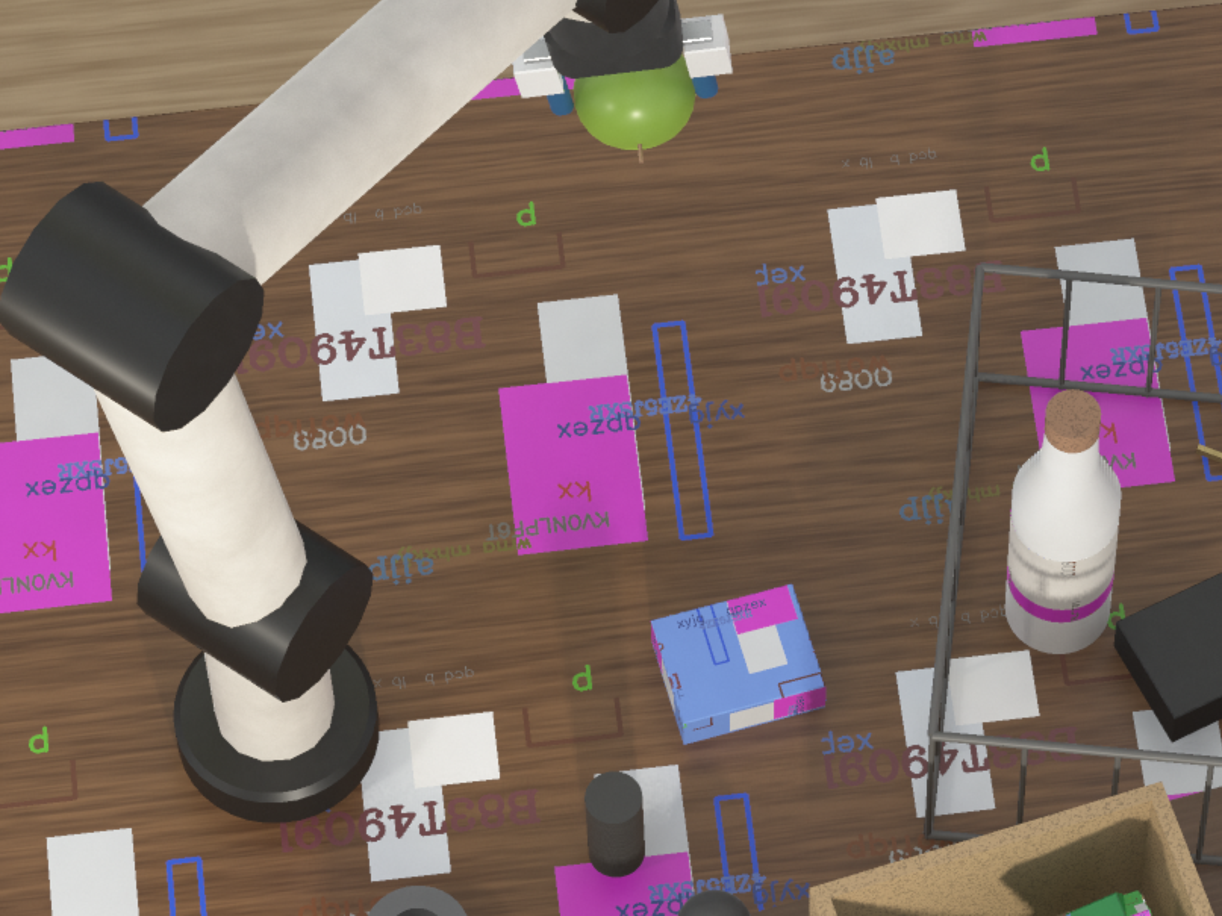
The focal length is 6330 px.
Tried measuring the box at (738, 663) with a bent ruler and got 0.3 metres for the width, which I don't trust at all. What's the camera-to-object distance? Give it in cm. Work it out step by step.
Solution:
Physical size ≈ 8.4 cm
Endpoints: (666, 683), (810, 644)
Size in pixels = sqrt((810 - 666)^2 + (683 - 644)^2) = 149 px
Distance = focal length * physical size / size in pixels = 6330 * 8.4 / 149 = 356.9 cm
